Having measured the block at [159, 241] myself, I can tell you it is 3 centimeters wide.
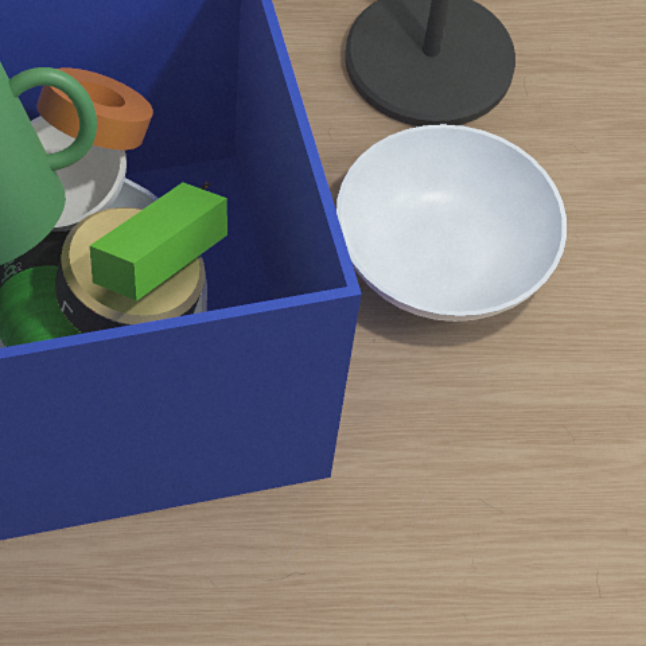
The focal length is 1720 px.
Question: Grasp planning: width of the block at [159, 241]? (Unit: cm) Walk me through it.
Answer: True size ≈ 3.0 cm (from the question)
There's nothing to calculate: the width is 3.0 cm.
